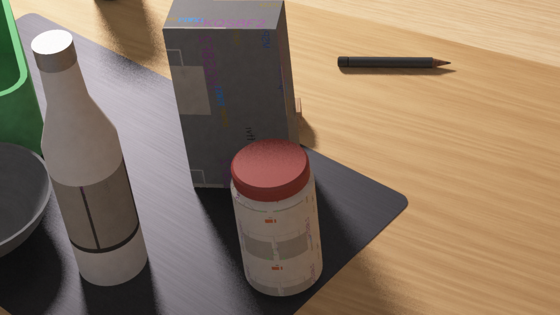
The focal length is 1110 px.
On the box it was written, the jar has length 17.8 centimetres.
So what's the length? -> It's 17.8 centimetres.
